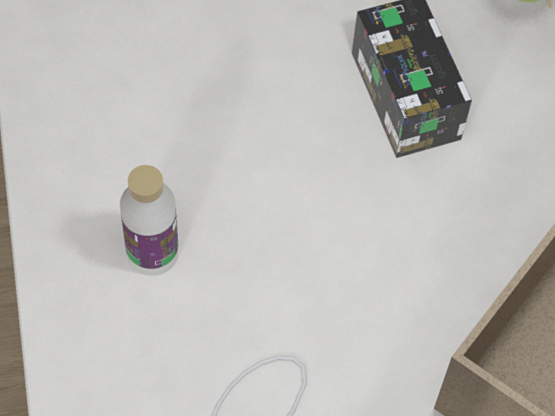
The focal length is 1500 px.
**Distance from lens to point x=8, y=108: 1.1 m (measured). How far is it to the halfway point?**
0.55 m

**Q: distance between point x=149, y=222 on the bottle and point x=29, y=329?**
0.12 m

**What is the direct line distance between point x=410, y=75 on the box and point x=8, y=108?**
0.29 m

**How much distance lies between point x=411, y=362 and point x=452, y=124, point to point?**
0.18 m

